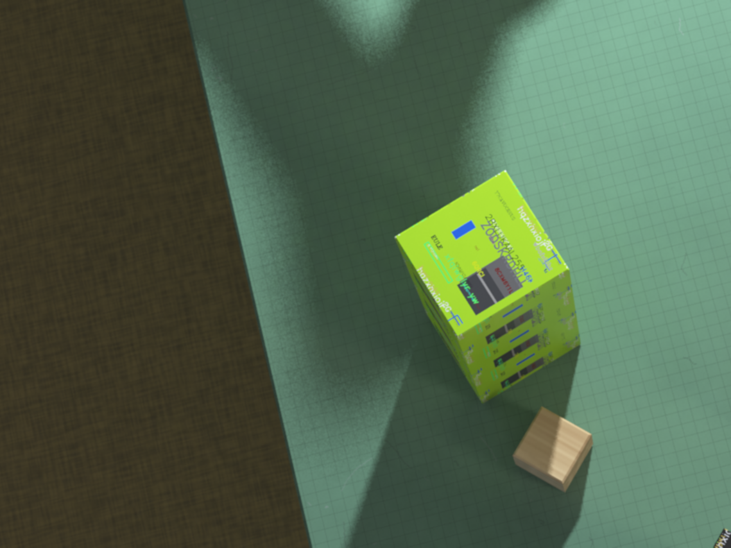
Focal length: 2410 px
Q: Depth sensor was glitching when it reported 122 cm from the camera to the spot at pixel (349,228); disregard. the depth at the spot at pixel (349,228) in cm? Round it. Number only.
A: 157
